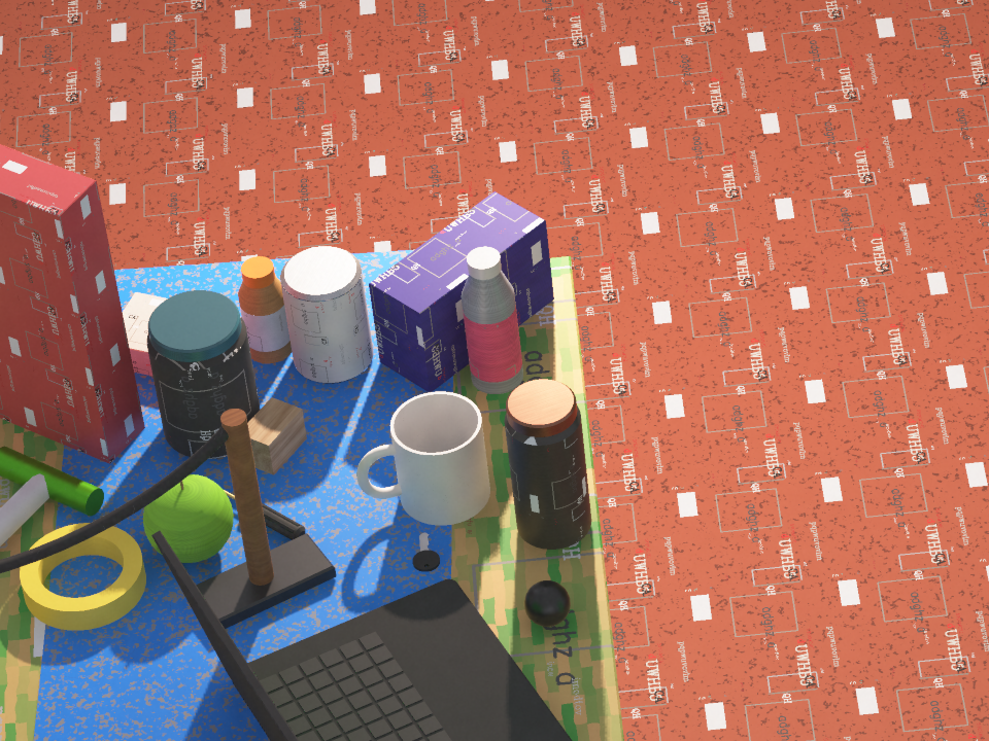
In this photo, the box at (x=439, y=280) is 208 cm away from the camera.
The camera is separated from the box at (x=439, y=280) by 208 cm.
